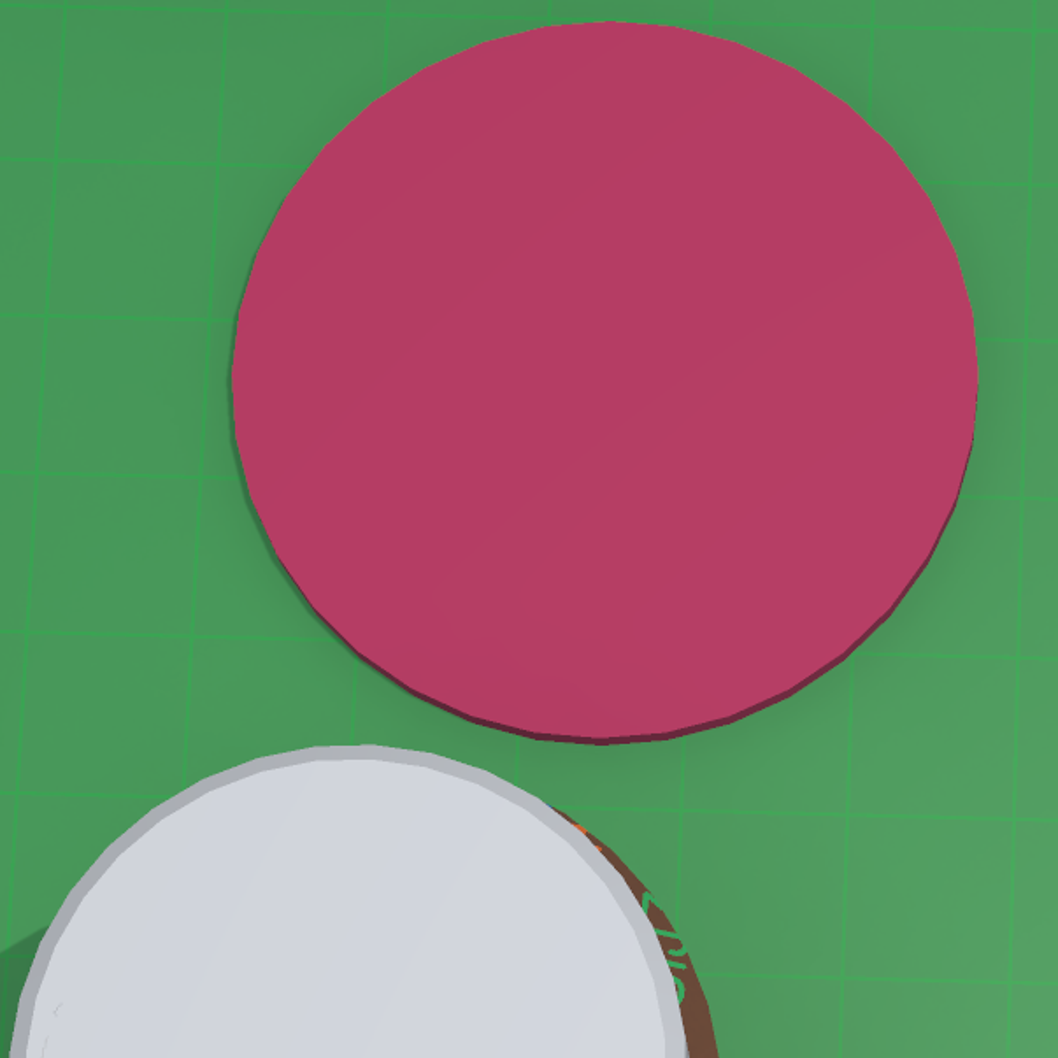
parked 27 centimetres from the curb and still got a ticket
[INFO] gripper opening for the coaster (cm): 9
